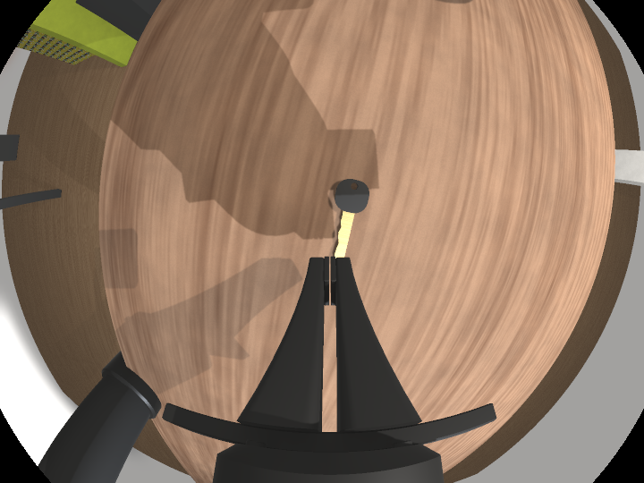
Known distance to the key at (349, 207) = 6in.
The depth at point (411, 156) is 6in.
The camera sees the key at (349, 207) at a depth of 6in.
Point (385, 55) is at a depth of 5in.
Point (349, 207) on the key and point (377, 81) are 4in apart.
